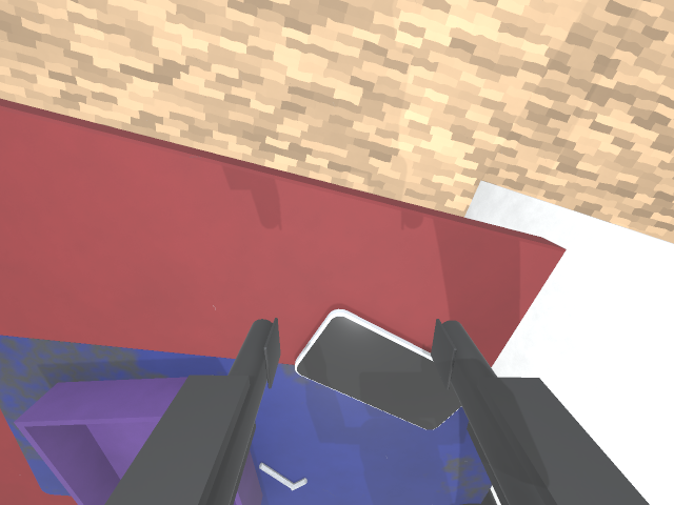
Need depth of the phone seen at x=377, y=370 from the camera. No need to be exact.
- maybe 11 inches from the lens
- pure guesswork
The camera sees the phone seen at x=377, y=370 at a depth of 9 inches.
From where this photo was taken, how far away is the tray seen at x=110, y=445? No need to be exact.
The depth of the tray seen at x=110, y=445 is 11 inches.
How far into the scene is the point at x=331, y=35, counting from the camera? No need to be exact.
The point at x=331, y=35 is at a depth of 32 inches.
